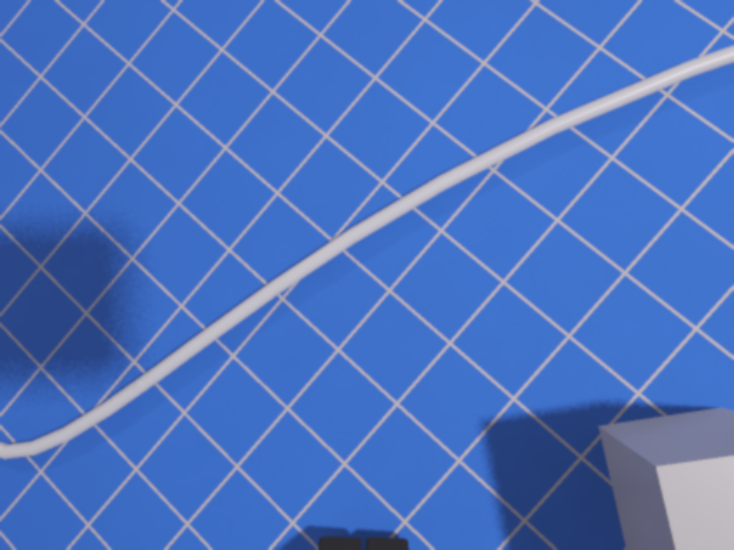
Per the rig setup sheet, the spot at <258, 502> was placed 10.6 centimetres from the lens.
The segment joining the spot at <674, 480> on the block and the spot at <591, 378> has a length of 3.1 centimetres.
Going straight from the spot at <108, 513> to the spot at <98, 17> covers 10.3 centimetres.
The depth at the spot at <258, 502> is 10.6 centimetres.
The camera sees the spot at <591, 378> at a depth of 9.8 centimetres.
